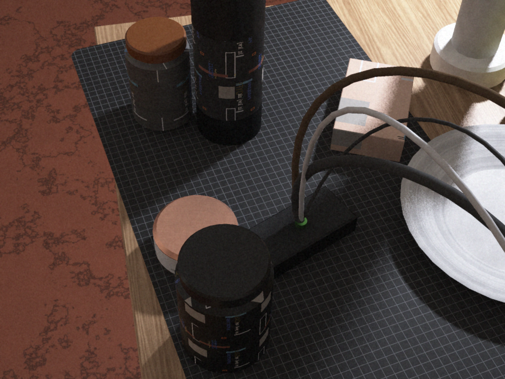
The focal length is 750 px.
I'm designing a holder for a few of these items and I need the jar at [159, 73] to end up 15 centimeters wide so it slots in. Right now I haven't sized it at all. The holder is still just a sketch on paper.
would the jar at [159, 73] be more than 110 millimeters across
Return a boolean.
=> False
